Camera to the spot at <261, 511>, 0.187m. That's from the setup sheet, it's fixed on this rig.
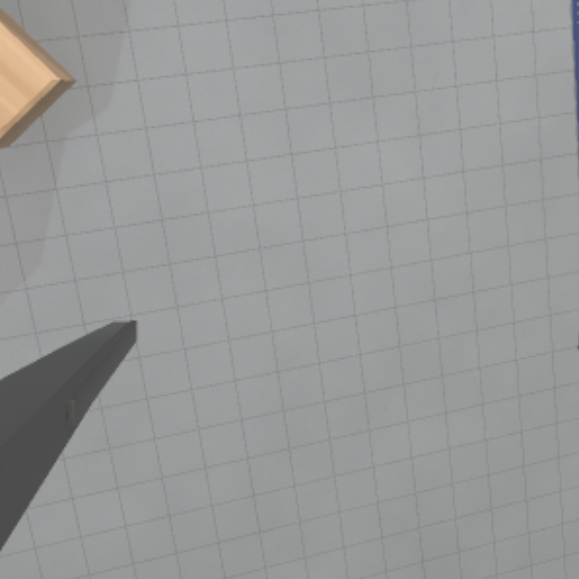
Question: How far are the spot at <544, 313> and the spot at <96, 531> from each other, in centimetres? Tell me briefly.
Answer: It comes to 13.2 centimeters.

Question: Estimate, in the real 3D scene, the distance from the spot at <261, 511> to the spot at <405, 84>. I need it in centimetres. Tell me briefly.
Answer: Straight line: 11.9 centimeters.

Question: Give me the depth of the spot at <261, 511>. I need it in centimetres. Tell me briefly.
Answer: That's 18.7 centimeters.

